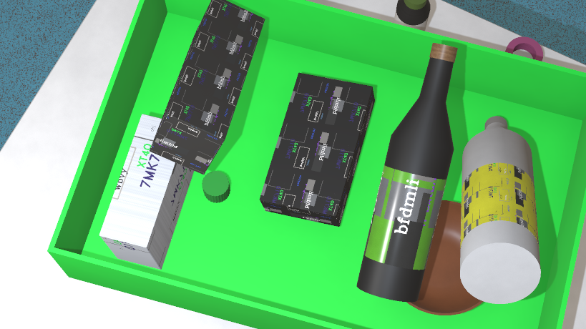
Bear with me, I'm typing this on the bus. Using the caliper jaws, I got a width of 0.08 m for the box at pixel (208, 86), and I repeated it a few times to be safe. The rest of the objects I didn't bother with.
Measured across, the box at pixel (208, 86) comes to 0.08 m.
